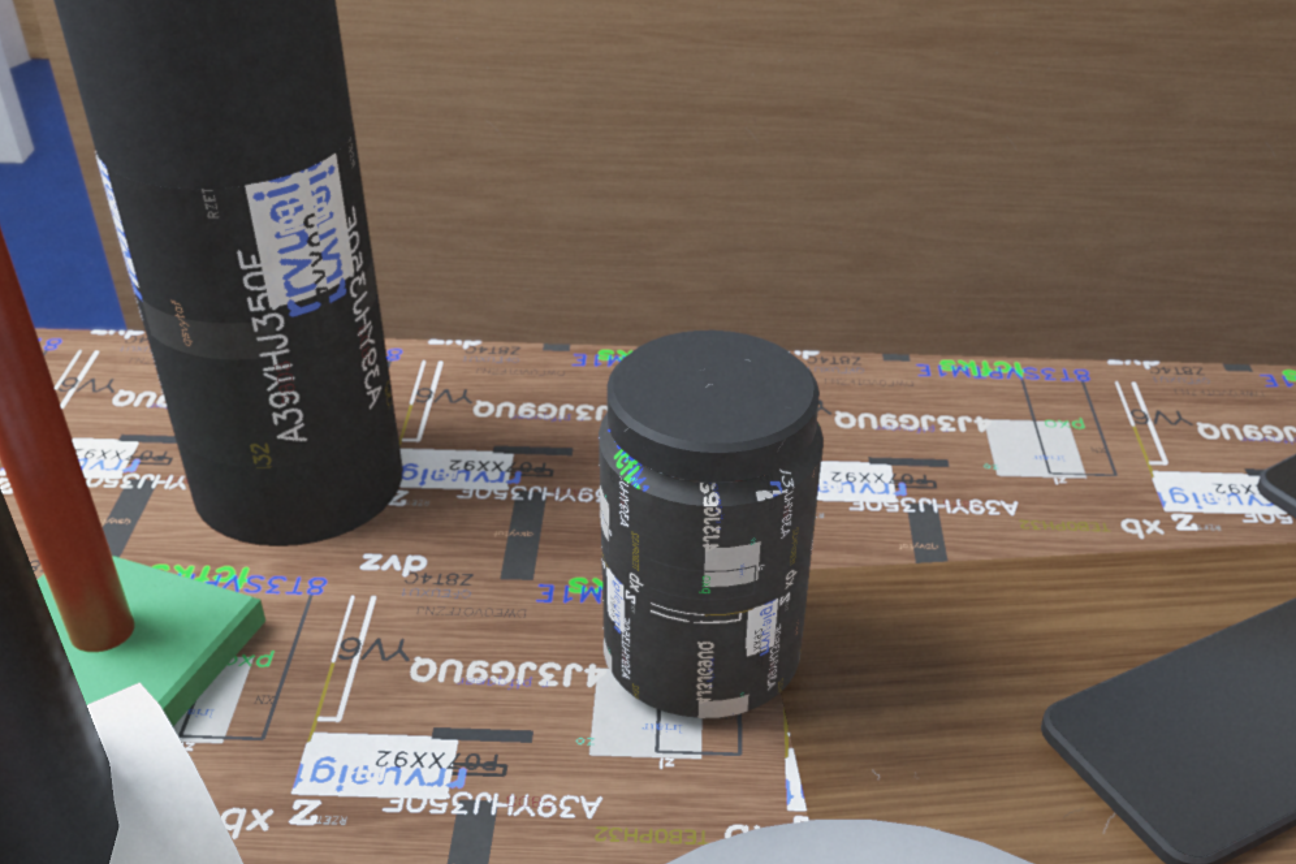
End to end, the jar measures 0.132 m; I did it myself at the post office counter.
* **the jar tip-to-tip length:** 0.132 m.
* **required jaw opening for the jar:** 0.068 m.
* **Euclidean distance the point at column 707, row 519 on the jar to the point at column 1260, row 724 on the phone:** 0.214 m.
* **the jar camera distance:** 0.413 m.
